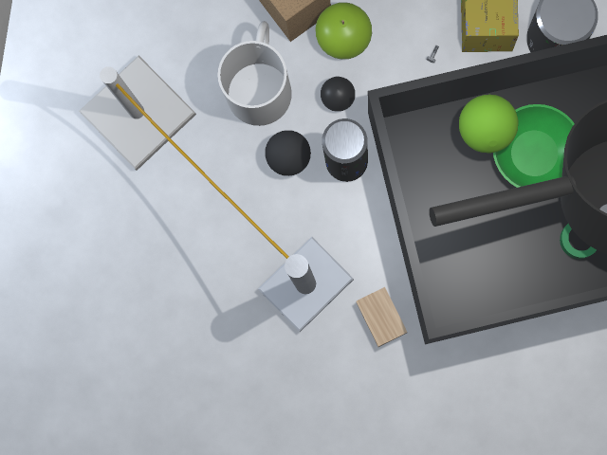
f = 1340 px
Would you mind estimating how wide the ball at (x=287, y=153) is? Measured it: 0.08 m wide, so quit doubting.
0.08 m
